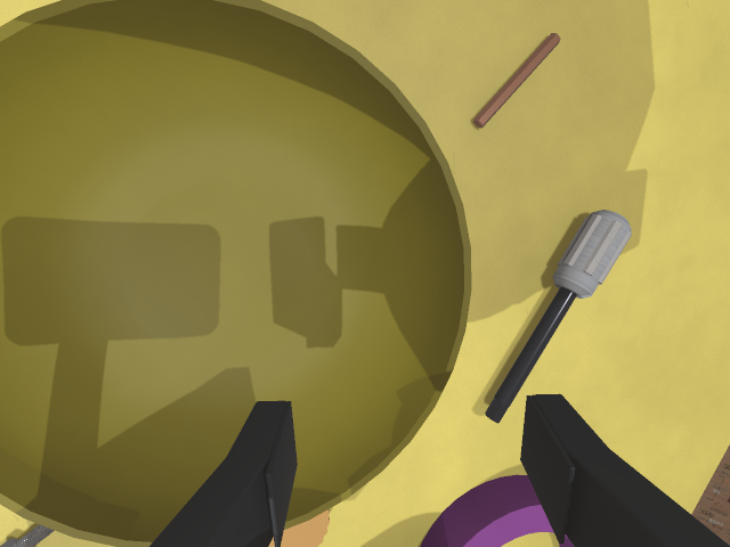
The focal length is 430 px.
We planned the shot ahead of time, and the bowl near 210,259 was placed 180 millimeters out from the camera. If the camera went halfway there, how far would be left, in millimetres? 90 millimeters
